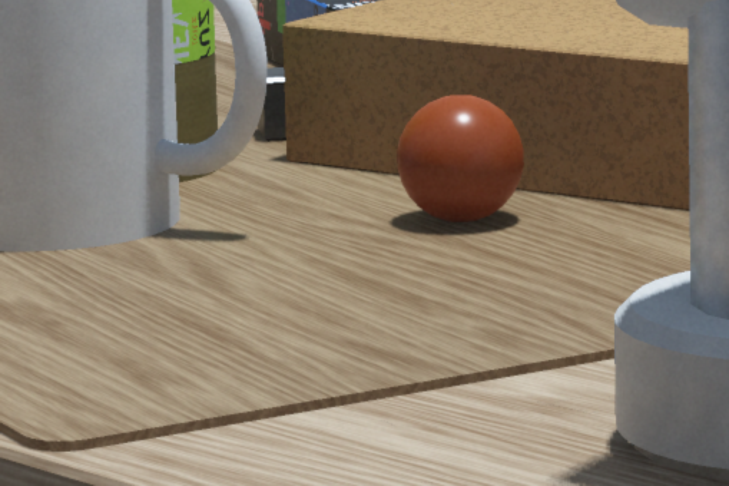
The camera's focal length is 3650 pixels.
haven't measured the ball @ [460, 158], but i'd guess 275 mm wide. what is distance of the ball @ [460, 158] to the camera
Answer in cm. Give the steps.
True size ≈ 3.9 cm
Edges: (397, 158), (523, 158)
Size in pixels = 523 − 397 = 126 px
Distance = focal length × true size / size in pixels = 3650 × 3.9 / 126 = 113.0 cm
